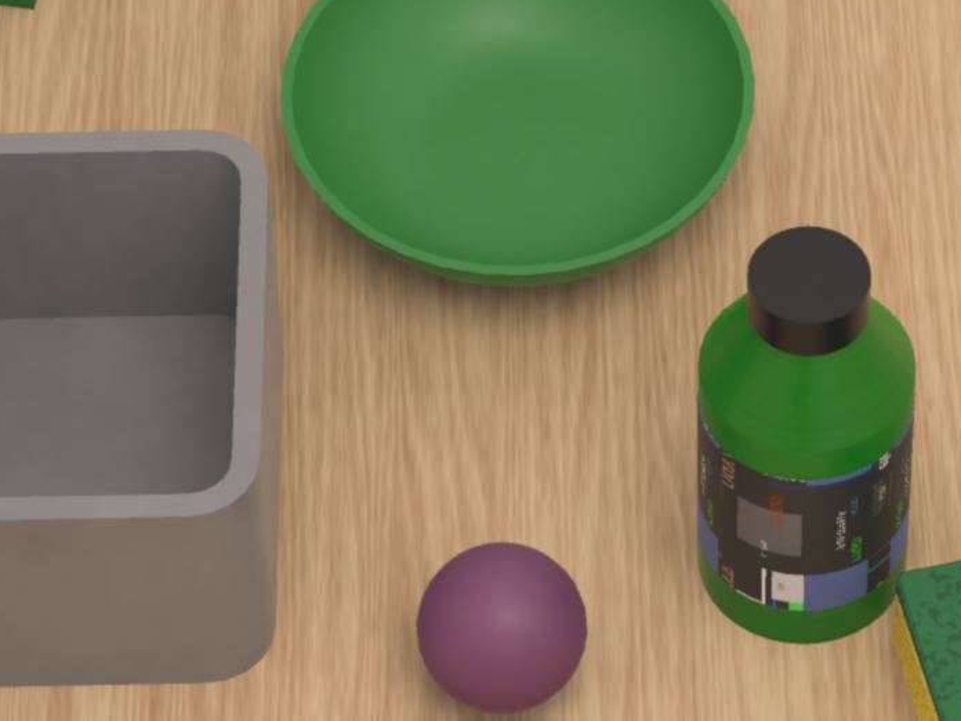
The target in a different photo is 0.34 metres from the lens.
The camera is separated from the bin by 1.51 metres.
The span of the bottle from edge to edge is 0.05 metres.
